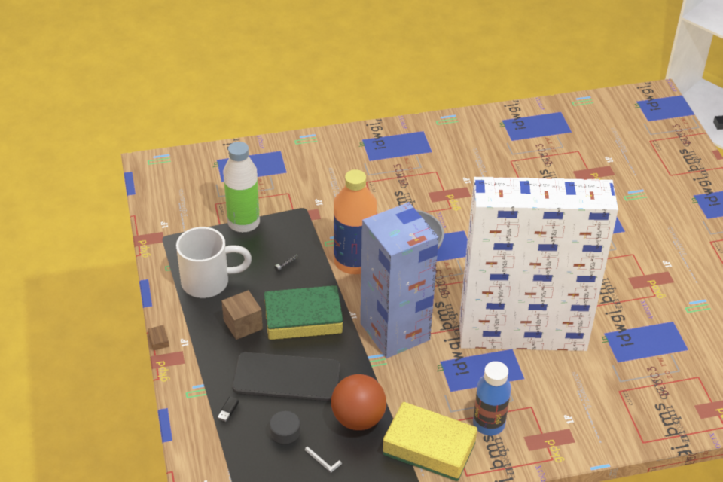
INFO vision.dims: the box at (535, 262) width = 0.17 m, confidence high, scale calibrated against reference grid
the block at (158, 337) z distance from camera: 1.62 m
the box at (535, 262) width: 0.17 m
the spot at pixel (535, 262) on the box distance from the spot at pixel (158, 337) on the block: 0.49 m
